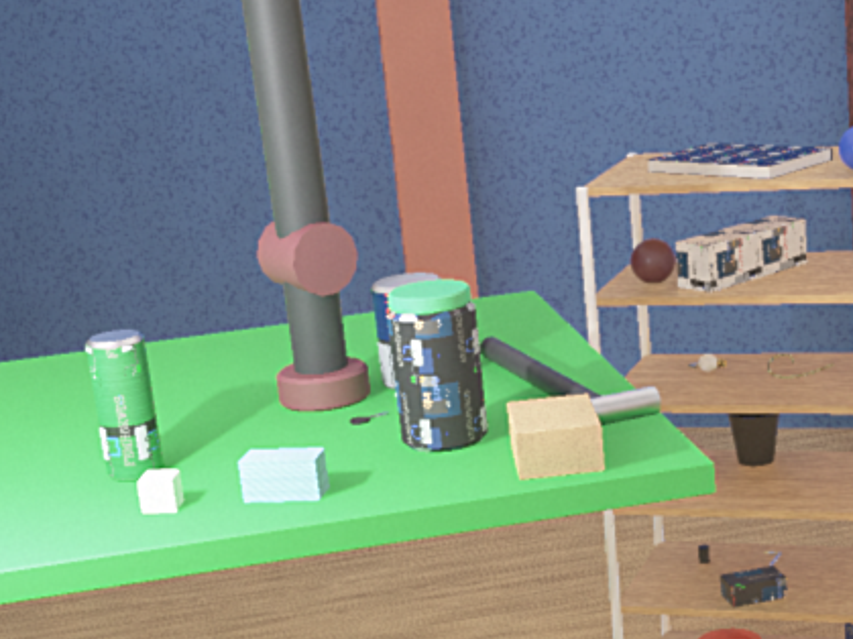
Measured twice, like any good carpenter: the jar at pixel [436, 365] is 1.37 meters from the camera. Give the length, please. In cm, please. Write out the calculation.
Depth ~ 137.0 cm (your figure)
Edge pixels: (427, 281), (446, 451)
Span in pixels = sqrt((446 - 427)**2 + (451 - 281)**2) = 171 px
Focal length ~ 1850 px
Actual span = depth * span in pixels / focal length = 137.0 * 171 / 1850 = 12.7 cm
